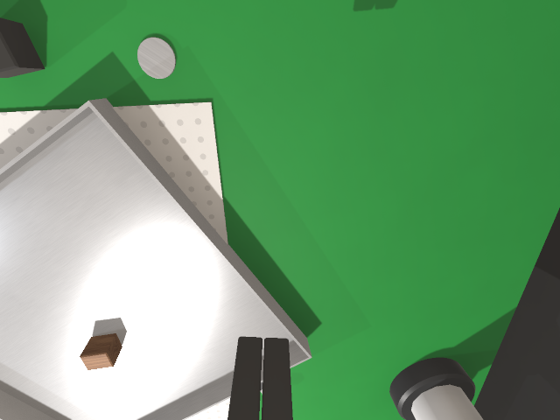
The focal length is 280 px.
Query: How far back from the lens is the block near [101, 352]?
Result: Approximately 22.9 cm.
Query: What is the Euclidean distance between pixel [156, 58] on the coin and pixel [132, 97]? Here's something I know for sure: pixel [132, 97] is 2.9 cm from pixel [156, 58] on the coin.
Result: 2.9 cm.
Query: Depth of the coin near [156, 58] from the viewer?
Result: Approximately 16.3 cm.
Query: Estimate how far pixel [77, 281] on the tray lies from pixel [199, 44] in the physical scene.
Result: Approximately 20.4 cm.
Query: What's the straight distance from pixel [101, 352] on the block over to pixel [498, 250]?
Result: Approximately 36.3 cm.
